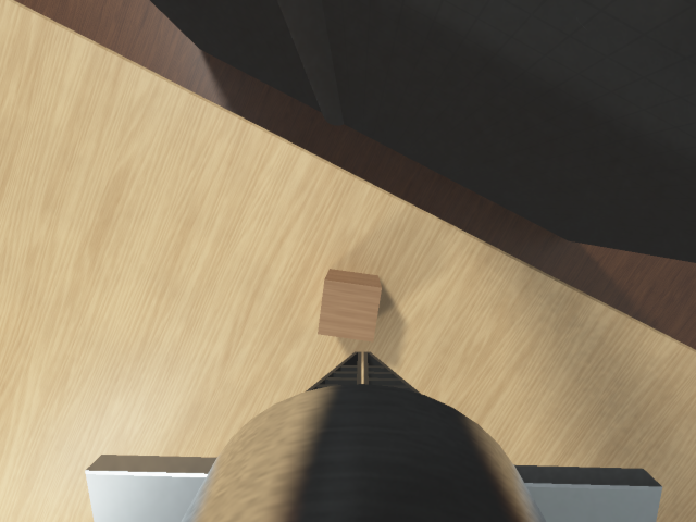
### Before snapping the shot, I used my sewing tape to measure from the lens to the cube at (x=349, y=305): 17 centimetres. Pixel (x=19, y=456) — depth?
22.6 centimetres

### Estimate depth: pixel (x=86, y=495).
23 centimetres

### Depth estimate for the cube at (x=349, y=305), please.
17 centimetres

